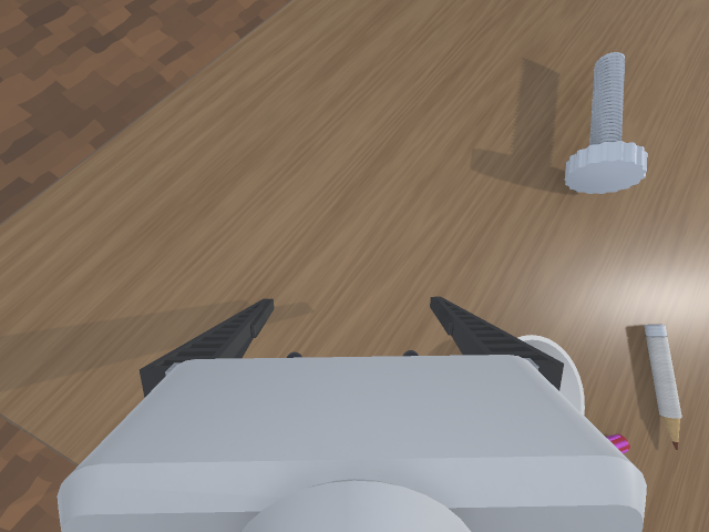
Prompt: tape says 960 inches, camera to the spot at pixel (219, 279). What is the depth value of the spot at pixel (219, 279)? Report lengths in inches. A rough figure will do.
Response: About 7 inches, going by the photo. Is 960 inches a typo?

